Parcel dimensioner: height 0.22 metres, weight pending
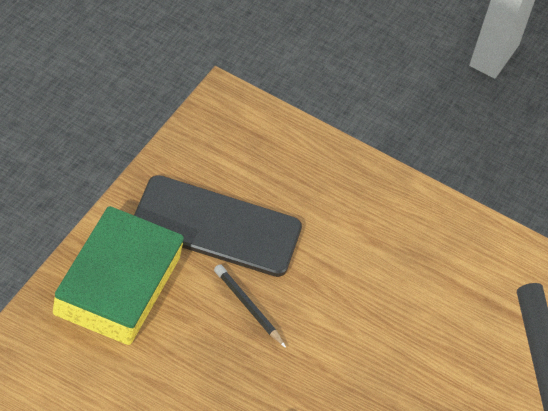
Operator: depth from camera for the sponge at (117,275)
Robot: 1.71 metres.
